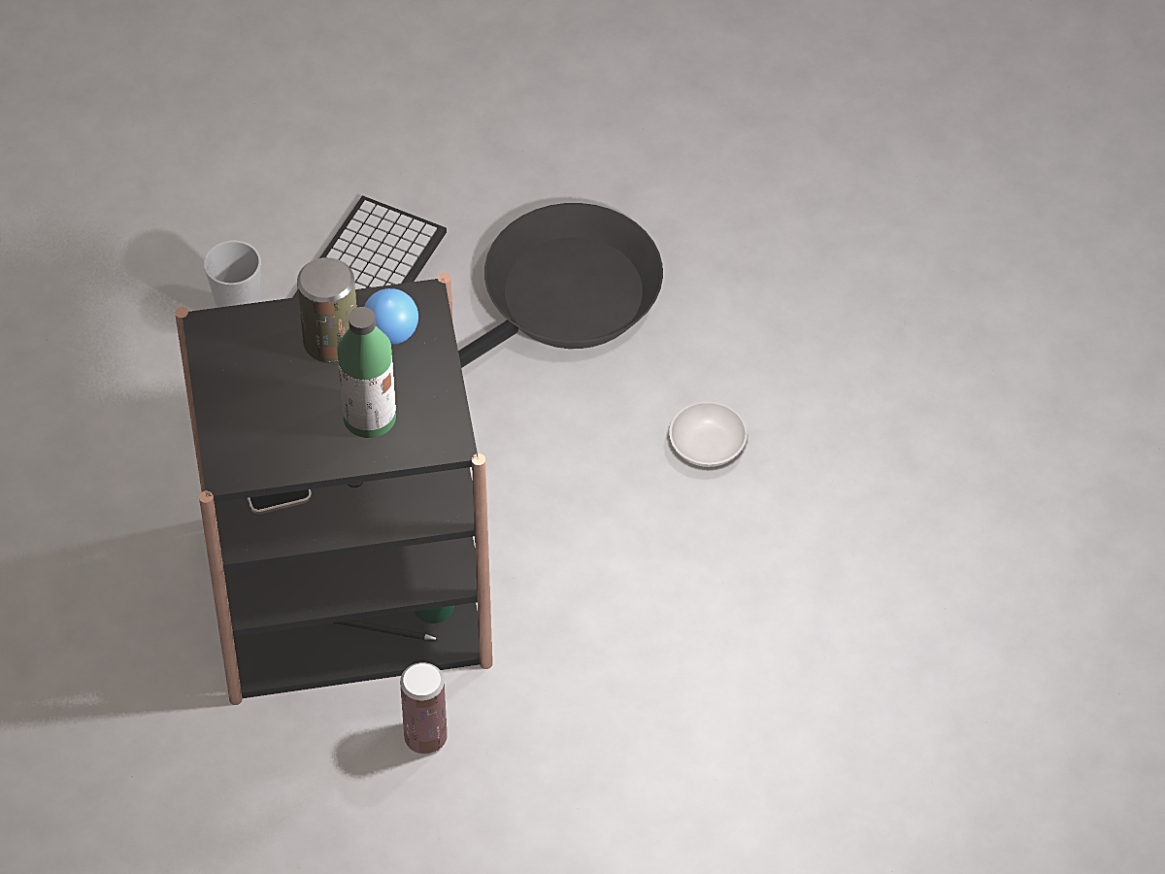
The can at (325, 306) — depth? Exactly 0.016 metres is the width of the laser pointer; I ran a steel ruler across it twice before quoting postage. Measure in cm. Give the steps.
Actual size ≈ 6.5 cm
Edge pixels: (300, 313), (356, 307)
Size in the image = √((356 - 300)² + (313 - 307)²) = 56 px
Focal length ≈ 3530 px
Depth = focal length · actual size / size in the image = 3530 · 6.5 / 56 = 409.7 cm
